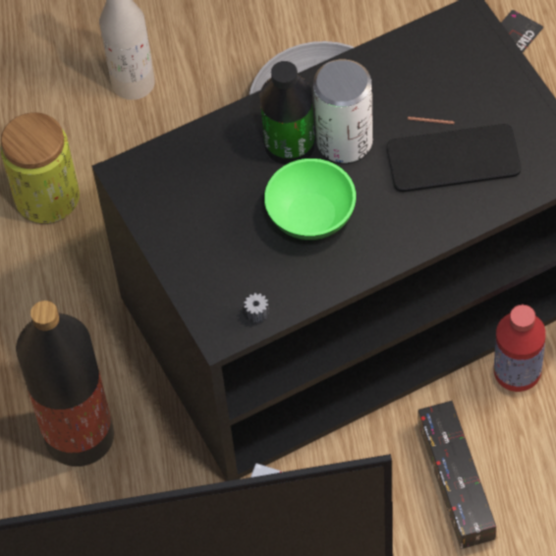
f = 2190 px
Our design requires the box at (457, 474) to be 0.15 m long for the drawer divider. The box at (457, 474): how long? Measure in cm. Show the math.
Distance ≈ 269.8 cm
Edge pixels: (433, 405), (480, 543)
Size in pixels = √((480 - 433)² + (543 - 405)²) = 146 px
Actual size = distance · size in pixels / focal length = 269.8 · 146 / 2190 = 18.0 cm
